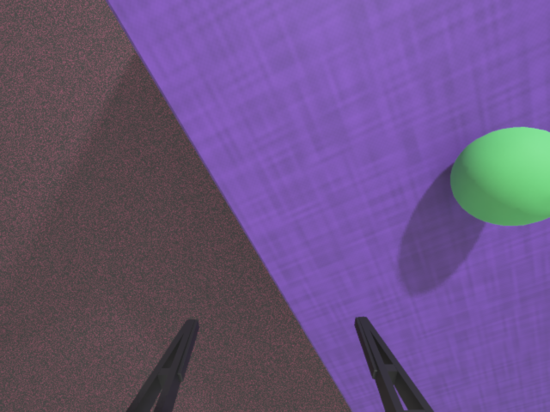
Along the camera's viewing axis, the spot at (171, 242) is 116 cm out.
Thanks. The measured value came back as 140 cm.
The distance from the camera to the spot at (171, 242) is 140 cm.
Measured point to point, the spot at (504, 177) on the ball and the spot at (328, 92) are 13 cm apart.
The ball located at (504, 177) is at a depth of 16 cm.
